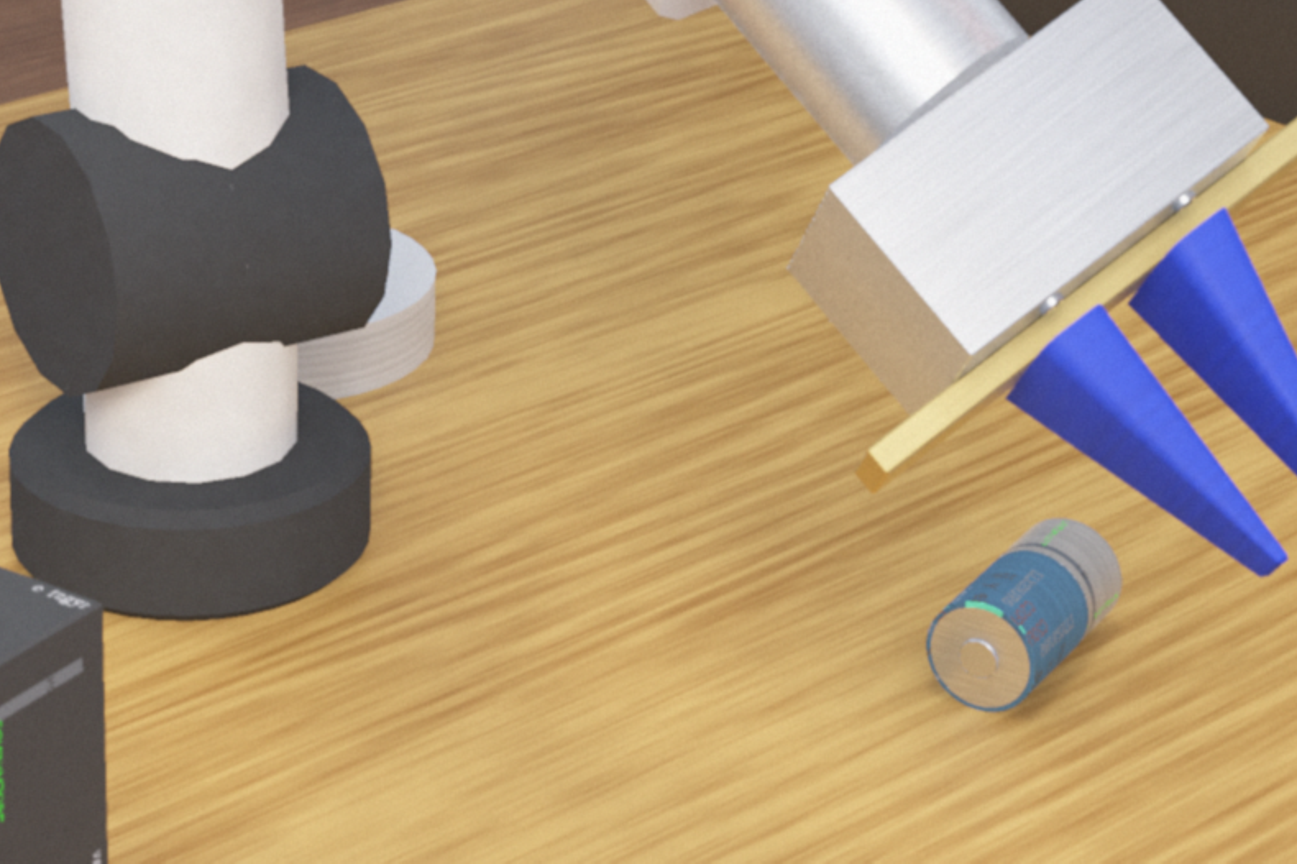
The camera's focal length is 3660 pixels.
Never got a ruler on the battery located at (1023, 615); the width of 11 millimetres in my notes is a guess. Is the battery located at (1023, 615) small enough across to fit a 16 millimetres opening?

nope

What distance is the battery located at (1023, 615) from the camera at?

997 millimetres

